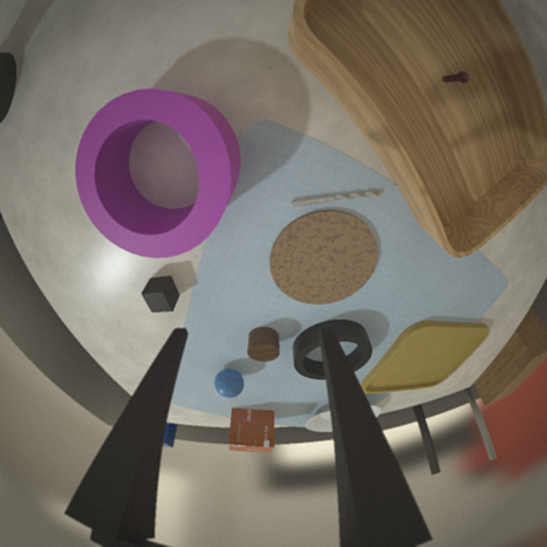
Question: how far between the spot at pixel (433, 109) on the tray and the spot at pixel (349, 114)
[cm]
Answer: 7.4 cm

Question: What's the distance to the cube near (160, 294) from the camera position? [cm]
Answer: 20.8 cm

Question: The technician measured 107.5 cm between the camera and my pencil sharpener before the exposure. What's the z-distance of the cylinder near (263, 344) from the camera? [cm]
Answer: 25.2 cm

